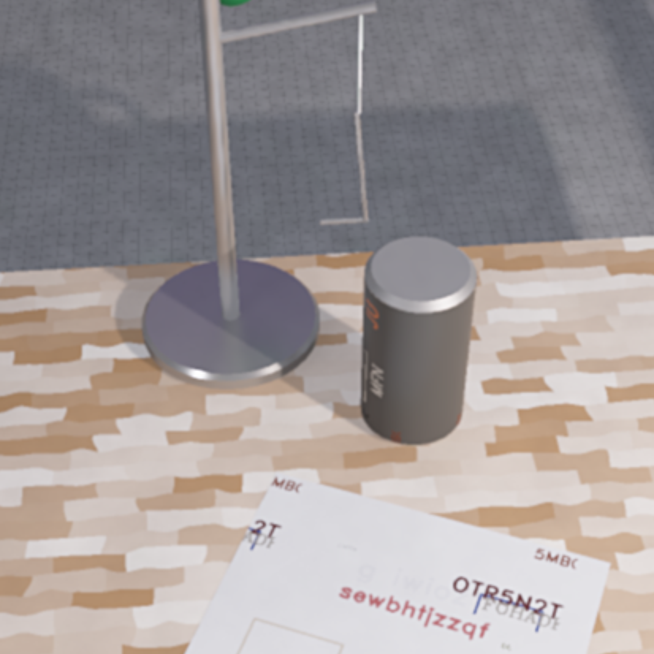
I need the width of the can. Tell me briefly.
The can: about 6.3 cm.
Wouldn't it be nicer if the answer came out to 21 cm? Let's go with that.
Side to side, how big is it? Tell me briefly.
I'd estimate 6.3 cm.
